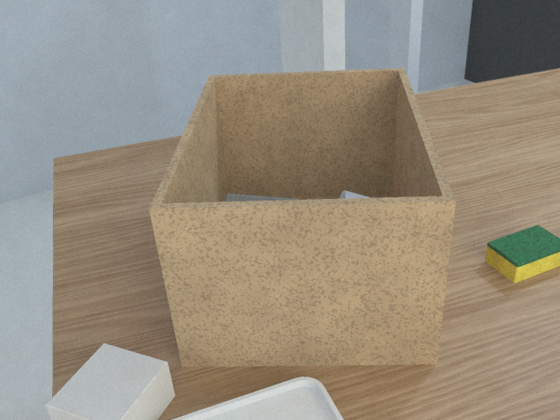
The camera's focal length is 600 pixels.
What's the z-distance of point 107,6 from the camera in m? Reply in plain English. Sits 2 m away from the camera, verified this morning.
It's 2 m, as stated.
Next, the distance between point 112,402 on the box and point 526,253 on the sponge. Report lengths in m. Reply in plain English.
Straight line: 0.413 m.
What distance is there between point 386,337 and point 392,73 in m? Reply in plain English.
I get 0.317 m.
